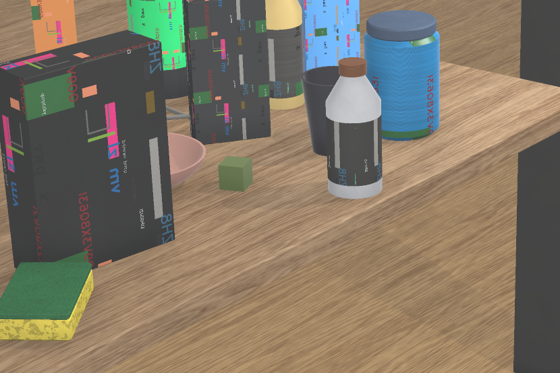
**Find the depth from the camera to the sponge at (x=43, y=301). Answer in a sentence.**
That's 1.47 metres.

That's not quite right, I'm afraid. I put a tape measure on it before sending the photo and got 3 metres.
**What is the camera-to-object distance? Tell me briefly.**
3 metres from the camera.

